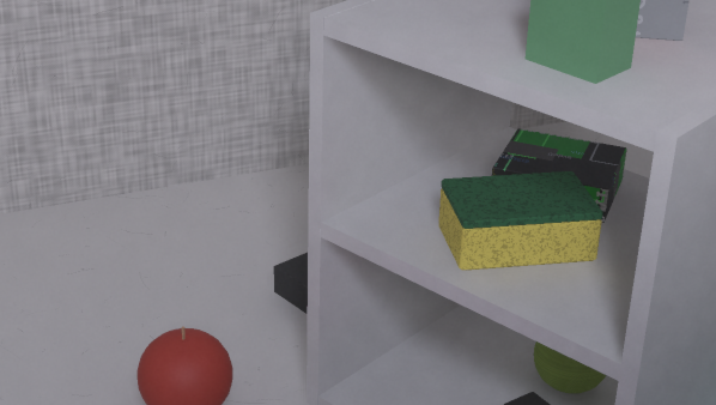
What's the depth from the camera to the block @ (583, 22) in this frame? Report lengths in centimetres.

about 73.8 cm

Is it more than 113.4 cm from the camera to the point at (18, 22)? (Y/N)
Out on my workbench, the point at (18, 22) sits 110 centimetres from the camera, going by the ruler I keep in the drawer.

N

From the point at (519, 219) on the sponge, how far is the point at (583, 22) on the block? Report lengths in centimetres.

about 14.9 cm

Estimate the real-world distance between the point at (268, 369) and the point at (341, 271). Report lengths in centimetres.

about 12.9 cm

